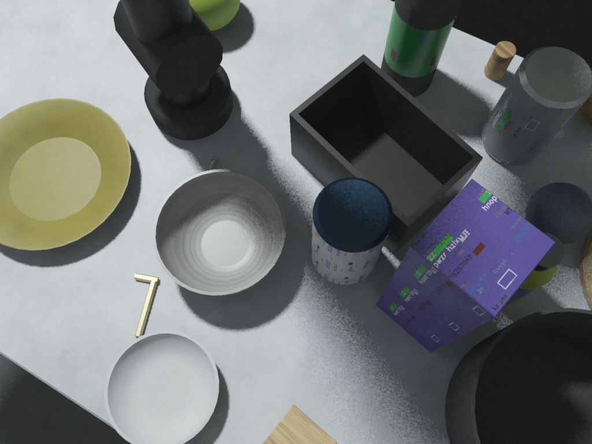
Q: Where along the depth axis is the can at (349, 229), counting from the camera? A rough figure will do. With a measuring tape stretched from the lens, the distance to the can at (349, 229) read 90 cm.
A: Depth: 90 cm.
